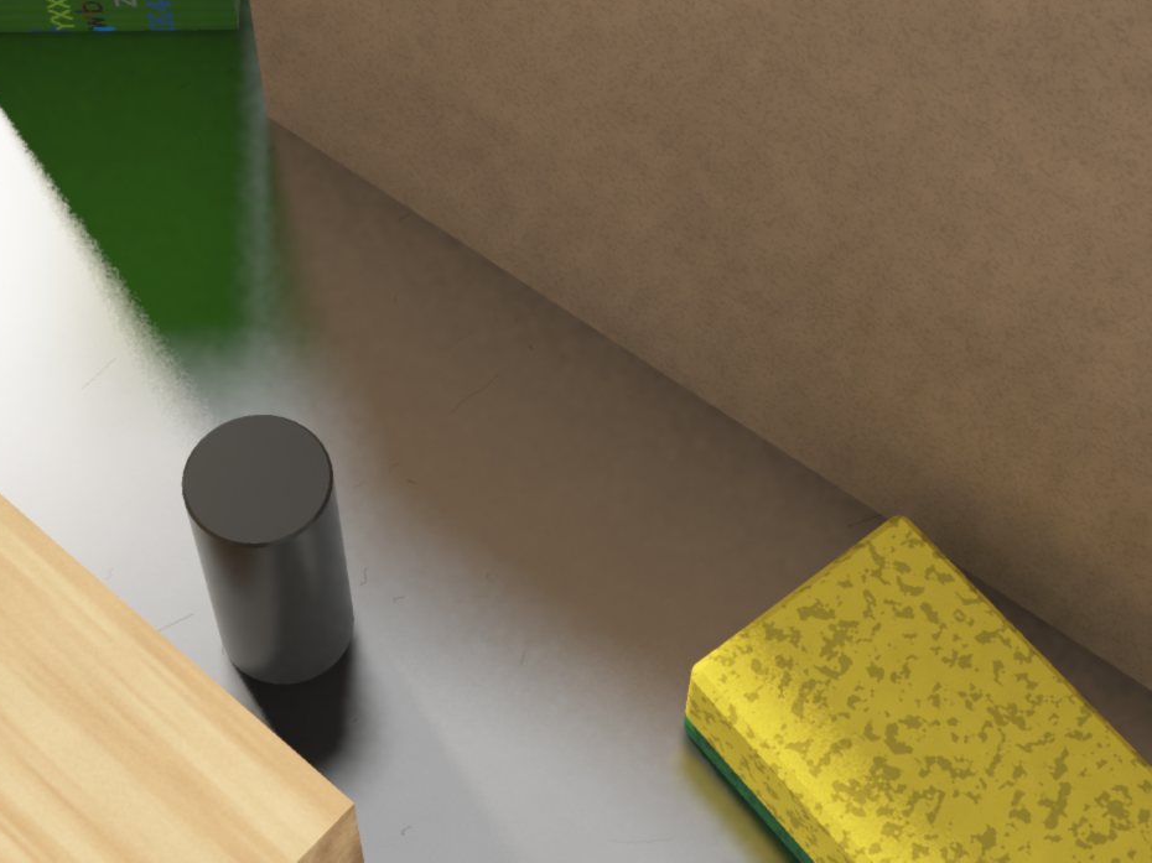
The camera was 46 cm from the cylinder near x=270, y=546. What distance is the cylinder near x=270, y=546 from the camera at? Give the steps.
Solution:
Distance = 46.0 cm (from the question)
Answer: 46.0 cm
